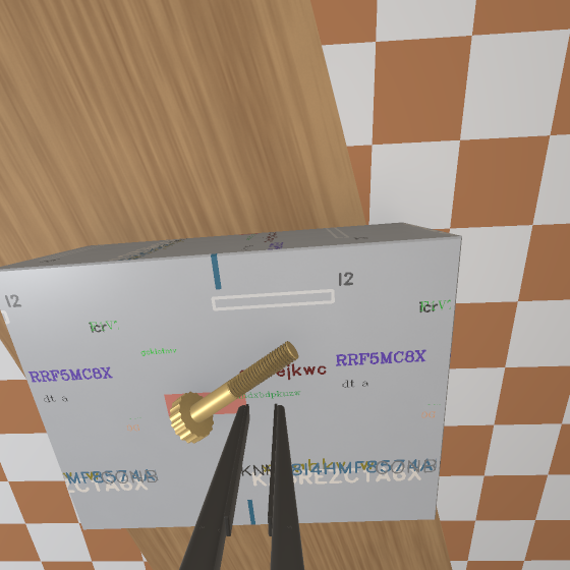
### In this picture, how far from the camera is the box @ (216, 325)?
About 11.9 cm

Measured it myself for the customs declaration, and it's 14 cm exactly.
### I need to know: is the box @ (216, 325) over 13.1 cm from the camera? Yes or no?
Yes

